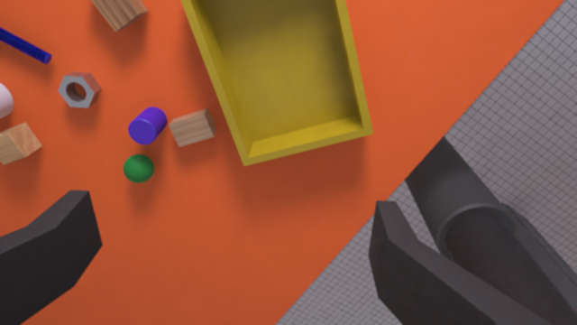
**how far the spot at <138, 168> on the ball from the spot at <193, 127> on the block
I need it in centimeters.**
7.5 cm

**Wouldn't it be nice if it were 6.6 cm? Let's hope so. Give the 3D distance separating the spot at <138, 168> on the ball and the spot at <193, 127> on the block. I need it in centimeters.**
7.5 cm

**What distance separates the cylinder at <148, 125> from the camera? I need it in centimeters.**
38.2 cm

